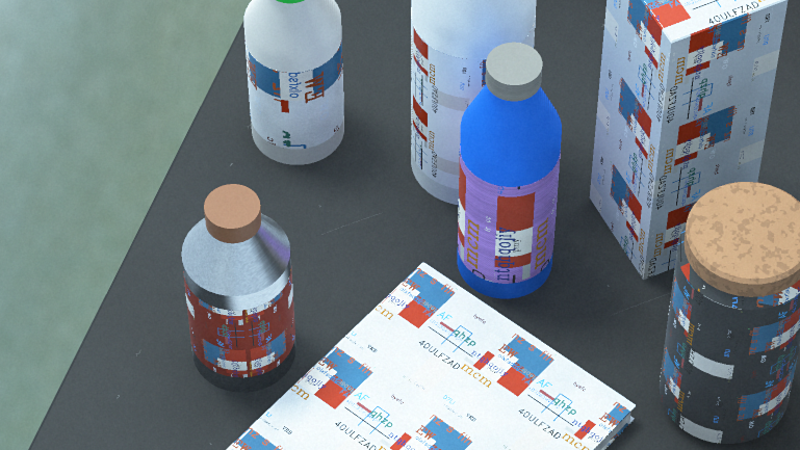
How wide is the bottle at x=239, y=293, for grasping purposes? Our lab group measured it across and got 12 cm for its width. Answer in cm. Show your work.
Real span = 12.0 cm (as stated)
No estimate is needed, so the answer is 12.0 cm.
